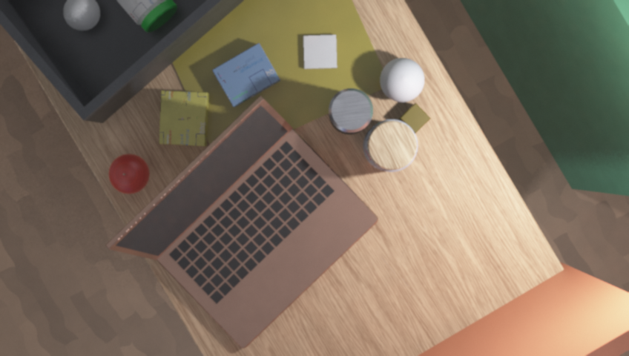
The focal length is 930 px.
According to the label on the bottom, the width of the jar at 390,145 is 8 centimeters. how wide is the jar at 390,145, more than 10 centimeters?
Nope
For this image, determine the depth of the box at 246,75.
148 centimeters
